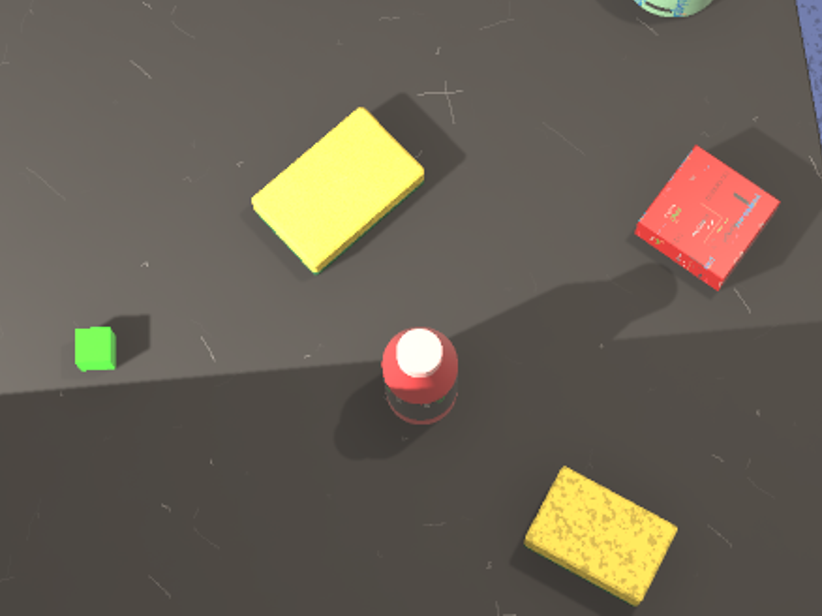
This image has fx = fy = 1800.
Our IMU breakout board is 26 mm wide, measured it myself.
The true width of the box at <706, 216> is 75 mm.
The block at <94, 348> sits 1273 mm from the camera.
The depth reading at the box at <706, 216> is 1295 mm.
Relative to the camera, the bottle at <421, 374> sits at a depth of 1180 mm.
